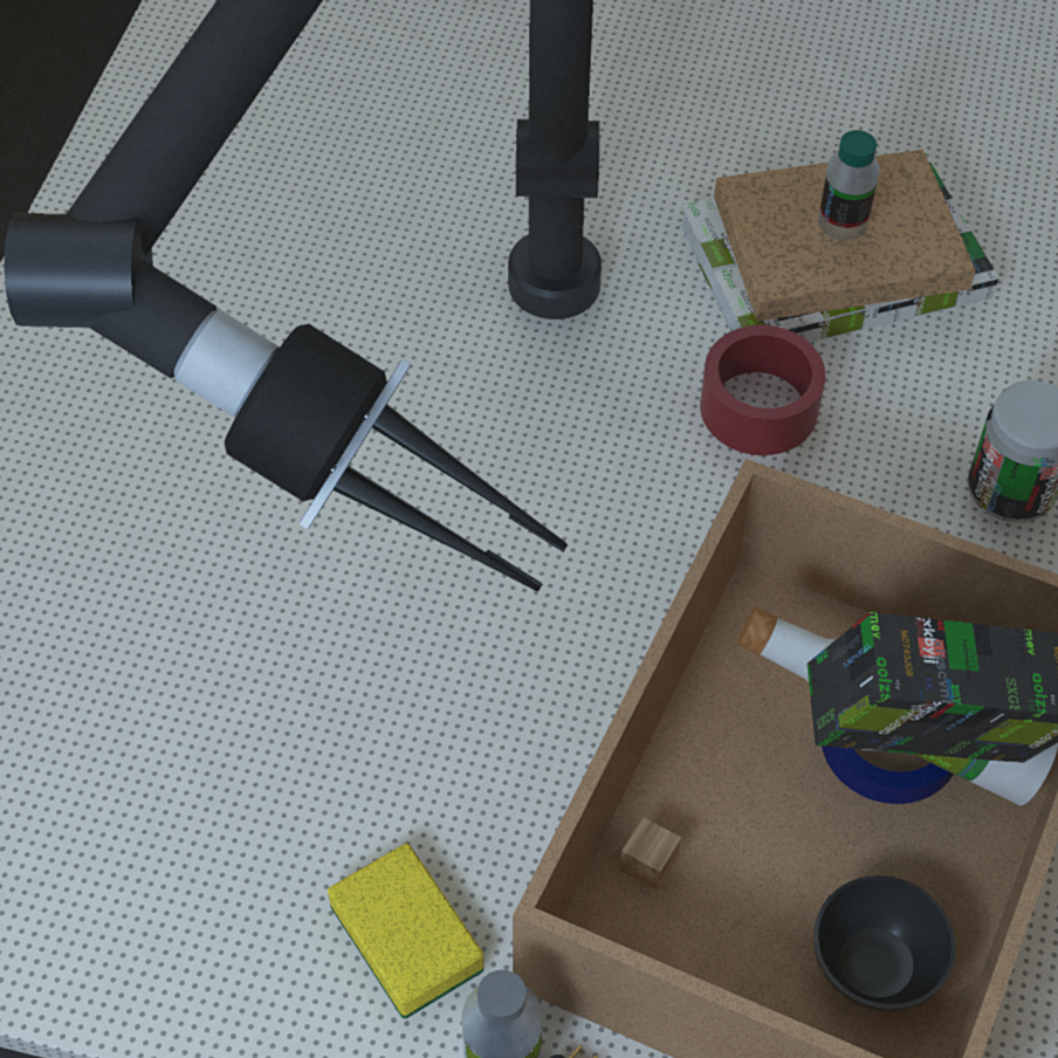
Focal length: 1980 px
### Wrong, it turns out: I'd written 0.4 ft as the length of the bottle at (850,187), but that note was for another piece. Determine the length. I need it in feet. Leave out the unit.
0.3

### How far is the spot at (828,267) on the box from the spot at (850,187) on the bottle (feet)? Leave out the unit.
0.2

